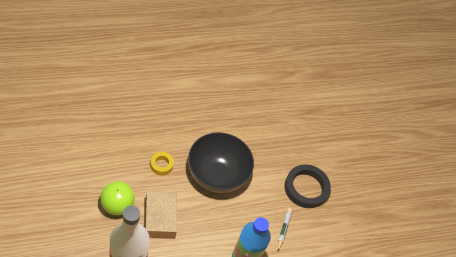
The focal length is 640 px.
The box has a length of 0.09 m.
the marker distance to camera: 1.26 m.
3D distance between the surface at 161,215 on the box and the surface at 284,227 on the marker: 0.25 m.
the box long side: 0.09 m.
